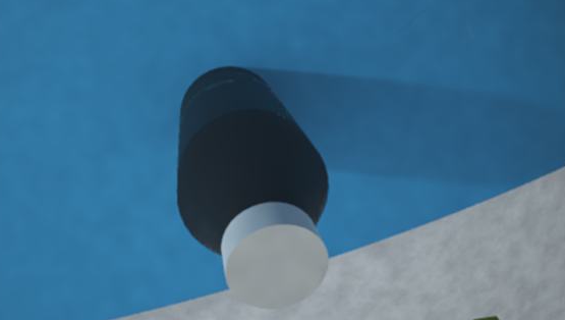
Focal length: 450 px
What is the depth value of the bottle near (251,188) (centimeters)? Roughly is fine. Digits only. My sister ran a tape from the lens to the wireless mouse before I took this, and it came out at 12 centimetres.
14
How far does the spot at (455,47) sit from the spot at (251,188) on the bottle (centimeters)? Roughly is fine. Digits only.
20
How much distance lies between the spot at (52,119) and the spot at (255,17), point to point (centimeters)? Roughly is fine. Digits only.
13
